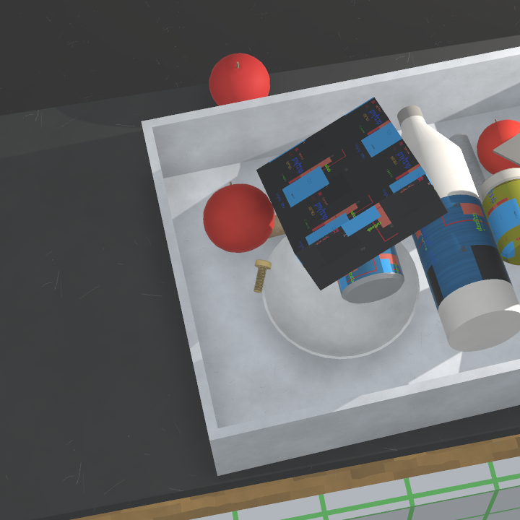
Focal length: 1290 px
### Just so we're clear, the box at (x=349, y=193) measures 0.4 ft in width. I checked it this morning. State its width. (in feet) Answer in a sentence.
Width-wise, the box at (x=349, y=193) comes in at 0.4 ft.

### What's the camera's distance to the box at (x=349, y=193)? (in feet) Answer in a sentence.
In camera coordinates, the box at (x=349, y=193) has a depth of 3.4 ft.

